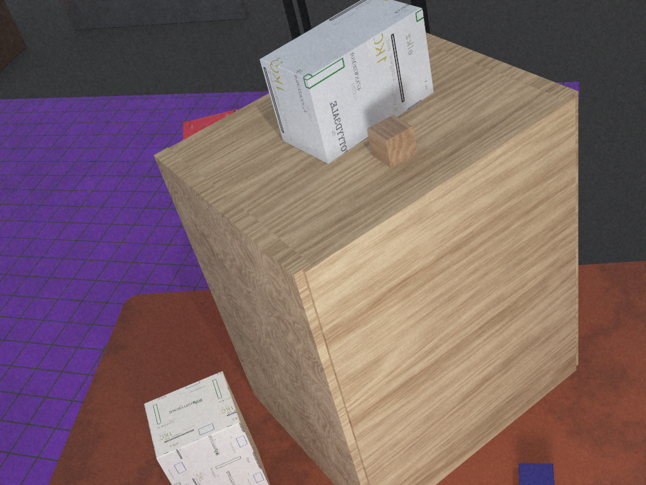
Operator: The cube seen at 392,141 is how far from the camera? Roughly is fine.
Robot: approx. 58 cm
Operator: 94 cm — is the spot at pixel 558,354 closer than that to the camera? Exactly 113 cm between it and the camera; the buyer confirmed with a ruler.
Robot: no
